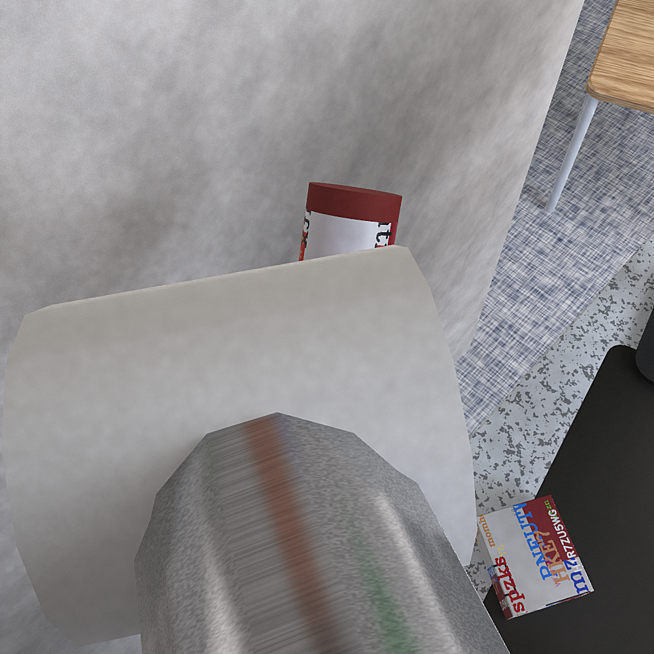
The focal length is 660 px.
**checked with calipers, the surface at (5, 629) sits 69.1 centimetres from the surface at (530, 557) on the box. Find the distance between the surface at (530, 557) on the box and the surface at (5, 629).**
69.1 centimetres.

